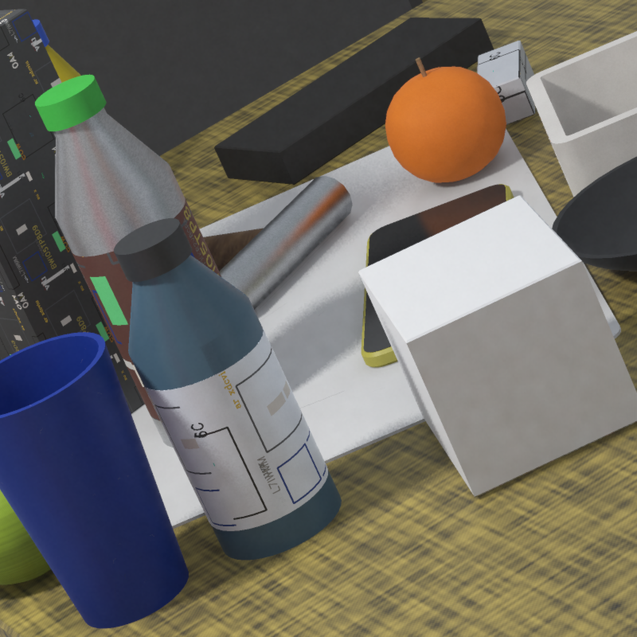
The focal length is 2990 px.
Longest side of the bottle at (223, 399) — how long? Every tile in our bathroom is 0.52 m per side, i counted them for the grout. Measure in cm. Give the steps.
Distance ~ 125.3 cm
Opposite edges: (141, 226), (293, 547)
Apparent span = sqrt((293 - 141)**2 + (547 - 226)**2) = 355 px
Physical span = distance * apparent span / focal length = 125.3 * 355 / 2990 = 14.9 cm
